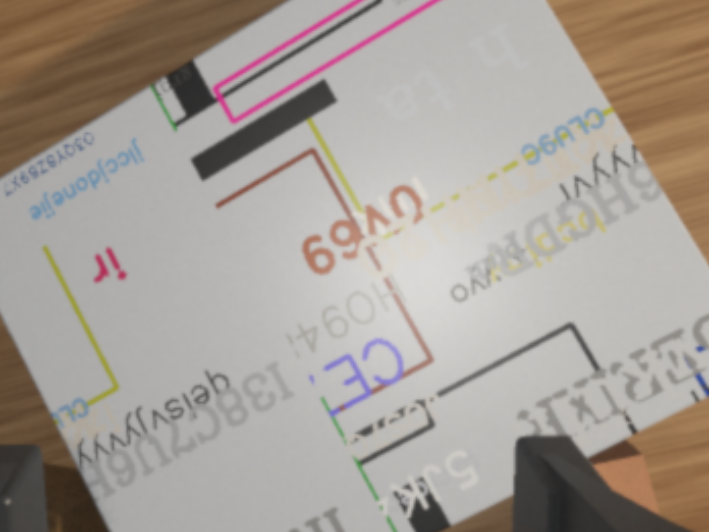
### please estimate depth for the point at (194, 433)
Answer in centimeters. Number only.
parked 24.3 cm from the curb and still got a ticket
23.8

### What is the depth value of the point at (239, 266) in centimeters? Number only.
23.7

